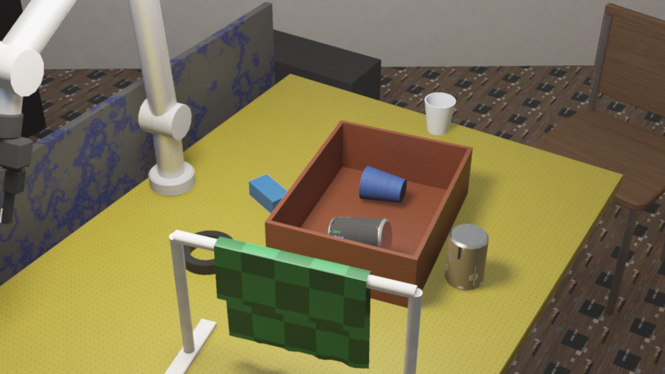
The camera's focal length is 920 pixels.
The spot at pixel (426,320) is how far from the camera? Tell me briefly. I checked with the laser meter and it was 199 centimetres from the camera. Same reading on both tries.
Based on your figure, 199 centimetres.
